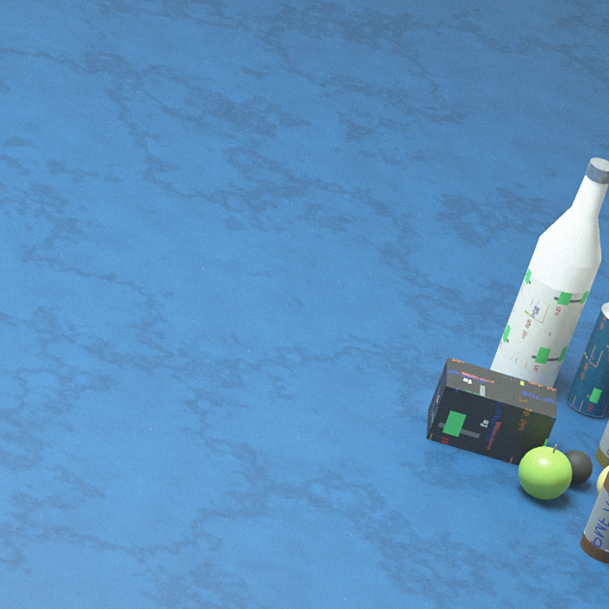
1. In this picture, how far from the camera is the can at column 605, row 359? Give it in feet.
Depth: 14.8 ft.
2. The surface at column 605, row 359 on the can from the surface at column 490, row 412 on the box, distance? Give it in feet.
It comes to 0.7 ft.
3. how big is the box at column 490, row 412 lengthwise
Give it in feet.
That's around 0.5 ft.
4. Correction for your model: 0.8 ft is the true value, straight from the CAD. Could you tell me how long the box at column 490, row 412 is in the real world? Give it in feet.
0.8 ft.
